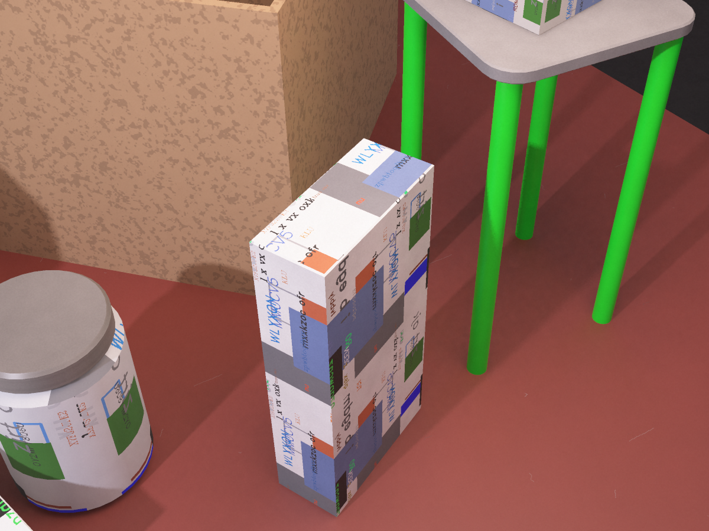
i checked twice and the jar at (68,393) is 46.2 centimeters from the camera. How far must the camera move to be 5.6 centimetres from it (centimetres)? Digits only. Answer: 40.6
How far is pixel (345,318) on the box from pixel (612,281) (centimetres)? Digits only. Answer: 24.1
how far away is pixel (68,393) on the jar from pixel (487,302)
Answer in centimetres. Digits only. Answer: 24
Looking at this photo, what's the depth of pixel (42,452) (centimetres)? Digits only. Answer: 48.4
